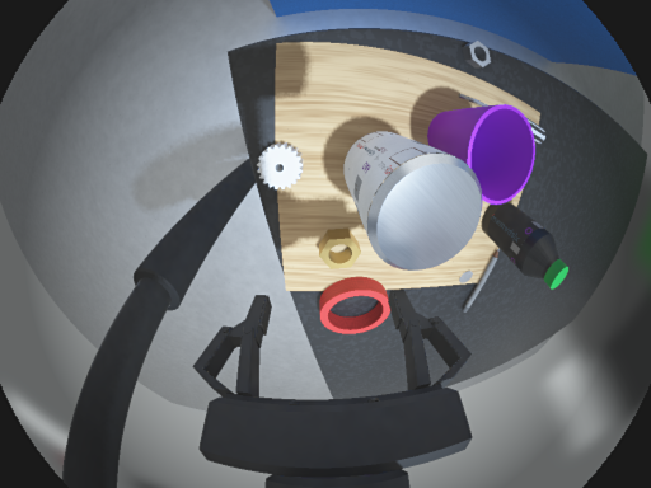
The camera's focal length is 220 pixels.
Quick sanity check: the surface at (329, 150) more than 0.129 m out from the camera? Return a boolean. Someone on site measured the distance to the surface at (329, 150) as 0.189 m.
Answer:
True
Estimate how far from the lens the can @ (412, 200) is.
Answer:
0.101 m
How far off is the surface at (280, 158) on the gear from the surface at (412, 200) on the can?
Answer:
0.117 m
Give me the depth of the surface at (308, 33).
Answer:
0.127 m
